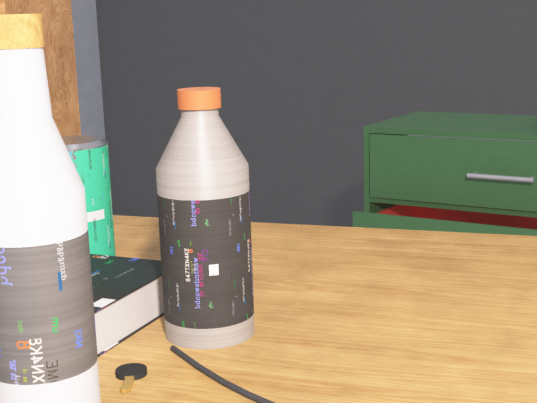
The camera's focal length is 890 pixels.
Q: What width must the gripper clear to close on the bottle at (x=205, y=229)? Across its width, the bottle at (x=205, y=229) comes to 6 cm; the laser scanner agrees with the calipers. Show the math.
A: True size = 6.0 cm (as stated)
Answer: 6.0 cm
